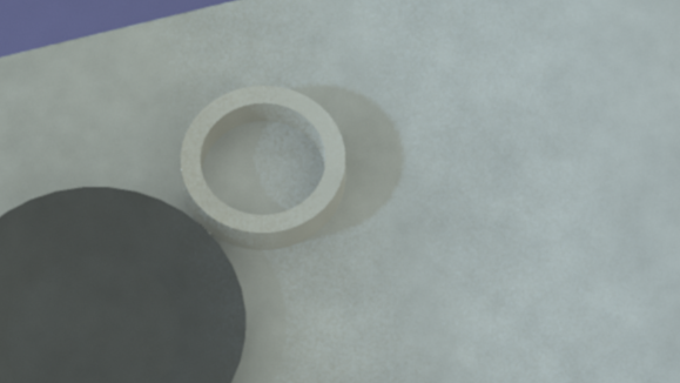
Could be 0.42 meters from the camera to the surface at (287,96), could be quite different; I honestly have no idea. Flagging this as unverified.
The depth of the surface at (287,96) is 3.48 meters.
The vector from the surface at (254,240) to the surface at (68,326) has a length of 0.12 meters.
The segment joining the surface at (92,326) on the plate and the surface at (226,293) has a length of 0.08 meters.
